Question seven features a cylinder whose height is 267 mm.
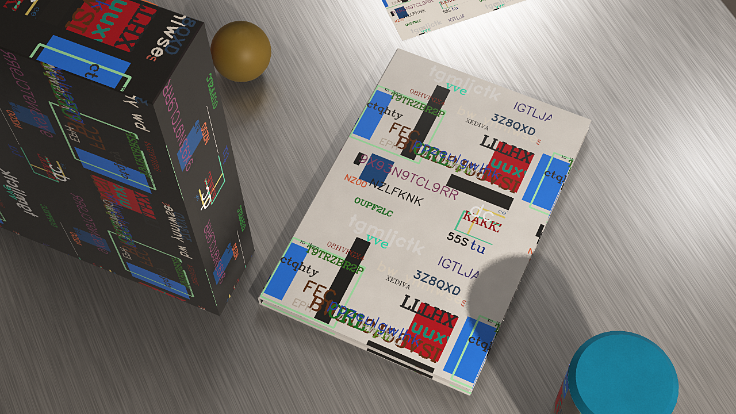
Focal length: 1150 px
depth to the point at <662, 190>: 890 mm.
